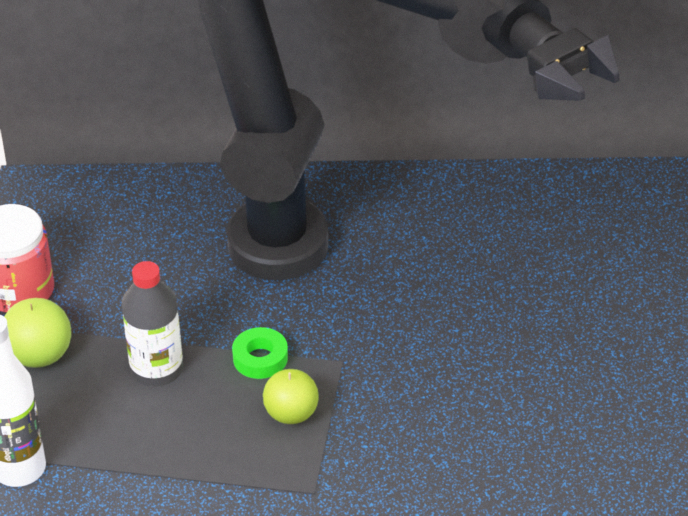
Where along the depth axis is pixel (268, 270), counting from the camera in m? 2.65
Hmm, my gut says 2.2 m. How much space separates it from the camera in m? 2.65
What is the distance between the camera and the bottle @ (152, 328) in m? 2.48
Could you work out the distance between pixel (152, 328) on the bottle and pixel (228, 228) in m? 0.25
